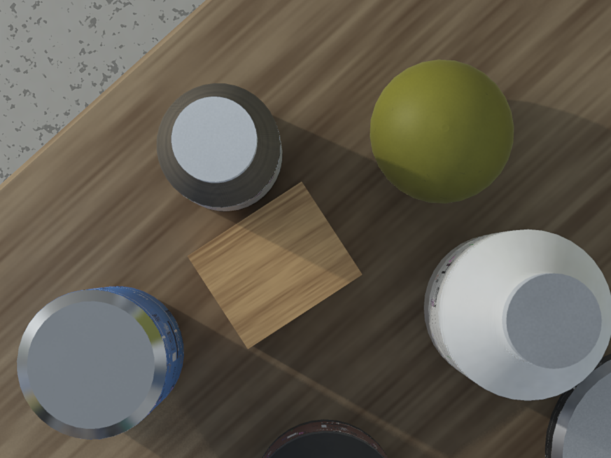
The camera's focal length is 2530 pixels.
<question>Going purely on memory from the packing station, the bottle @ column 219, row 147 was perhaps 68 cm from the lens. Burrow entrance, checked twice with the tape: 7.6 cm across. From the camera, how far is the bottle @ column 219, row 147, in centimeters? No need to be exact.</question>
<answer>roughly 89 cm</answer>
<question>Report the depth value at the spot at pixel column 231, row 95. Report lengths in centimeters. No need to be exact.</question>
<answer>roughly 92 cm</answer>
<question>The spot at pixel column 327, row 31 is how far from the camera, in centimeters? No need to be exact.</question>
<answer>roughly 102 cm</answer>
